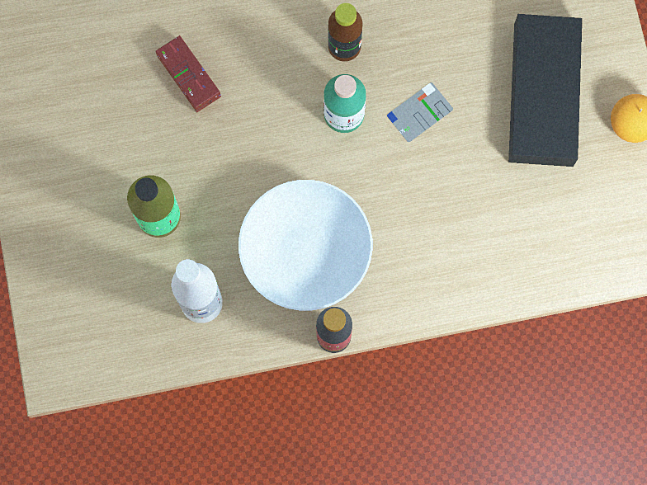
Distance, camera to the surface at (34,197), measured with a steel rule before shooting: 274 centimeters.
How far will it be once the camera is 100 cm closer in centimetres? 174
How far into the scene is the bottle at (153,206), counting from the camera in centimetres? 256
